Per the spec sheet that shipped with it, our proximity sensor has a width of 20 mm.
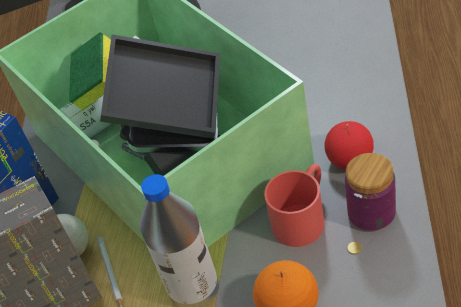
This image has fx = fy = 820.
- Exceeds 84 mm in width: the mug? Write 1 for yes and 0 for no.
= 0
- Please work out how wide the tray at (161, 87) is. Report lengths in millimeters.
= 149
